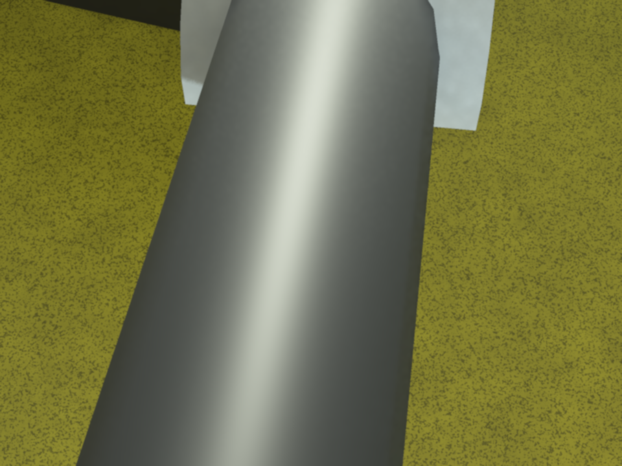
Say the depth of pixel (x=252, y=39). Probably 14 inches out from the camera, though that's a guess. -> 15.2 inches
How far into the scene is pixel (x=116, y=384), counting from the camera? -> 11.5 inches
